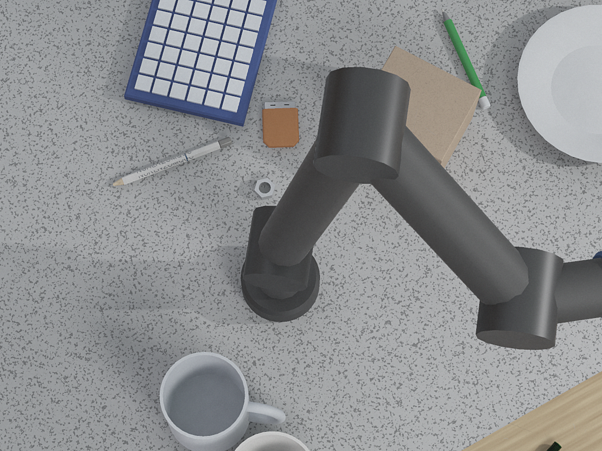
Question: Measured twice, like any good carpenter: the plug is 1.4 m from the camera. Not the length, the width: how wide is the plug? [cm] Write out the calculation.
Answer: Depth = 140.0 cm (given)
Endpoints: (262, 125), (298, 123)
Size in pixels = √((298 − 262)² + (125 − 123)²) = 36 px
Focal length ≈ 1580 px
Actual size = depth × size in pixels / focal length = 140.0 × 36 / 1580 = 3.2 cm
